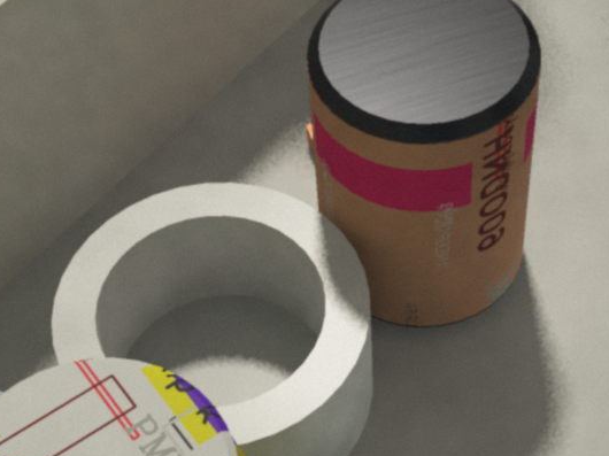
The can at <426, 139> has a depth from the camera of 47.2 centimeters.
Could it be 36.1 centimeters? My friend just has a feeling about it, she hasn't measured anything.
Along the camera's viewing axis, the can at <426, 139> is 47.2 centimeters out.
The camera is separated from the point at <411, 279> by 53 centimeters.
